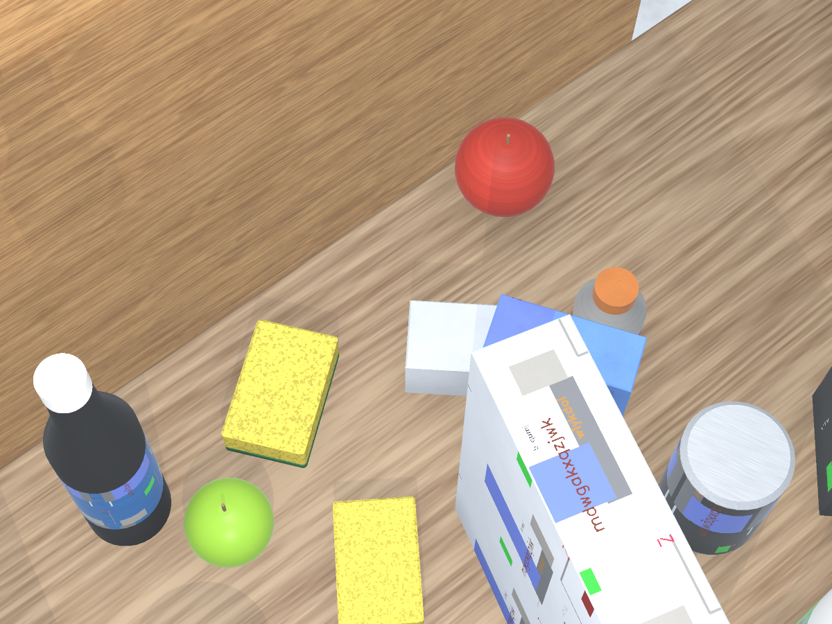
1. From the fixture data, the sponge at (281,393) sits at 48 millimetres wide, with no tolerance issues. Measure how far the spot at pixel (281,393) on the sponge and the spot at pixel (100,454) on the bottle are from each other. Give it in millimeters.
Around 138 millimetres.
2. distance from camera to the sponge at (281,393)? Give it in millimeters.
Around 785 millimetres.
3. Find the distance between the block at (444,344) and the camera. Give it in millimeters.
Around 784 millimetres.
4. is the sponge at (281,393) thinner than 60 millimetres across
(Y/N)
Y.
